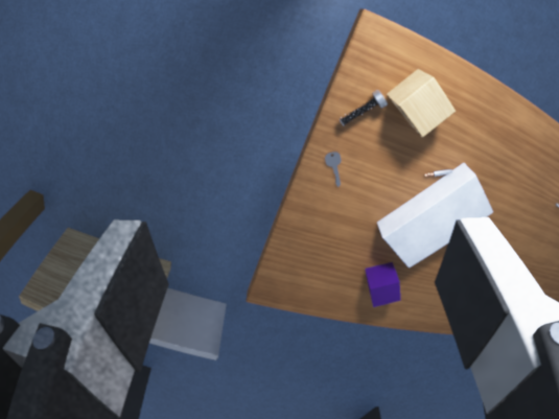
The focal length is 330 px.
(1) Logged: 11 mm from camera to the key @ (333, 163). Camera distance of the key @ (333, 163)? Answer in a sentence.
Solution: Roughly 432 mm. The 11 mm figure must have the wrong number or unit.
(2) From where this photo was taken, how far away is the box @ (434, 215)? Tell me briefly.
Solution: 432 mm, roughly.
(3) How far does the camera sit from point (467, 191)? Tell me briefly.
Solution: 409 mm from the camera.
